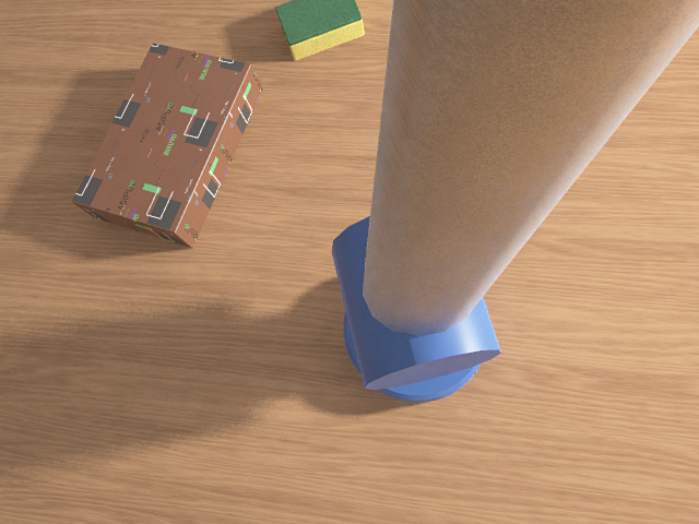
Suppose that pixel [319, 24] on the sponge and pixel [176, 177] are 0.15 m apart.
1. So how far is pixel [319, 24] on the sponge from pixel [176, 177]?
0.15 m
